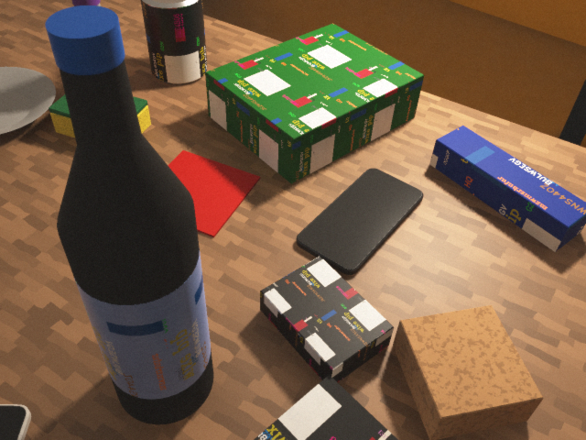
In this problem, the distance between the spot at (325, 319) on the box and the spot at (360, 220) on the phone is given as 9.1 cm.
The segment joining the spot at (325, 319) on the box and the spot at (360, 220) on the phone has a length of 9.1 cm.
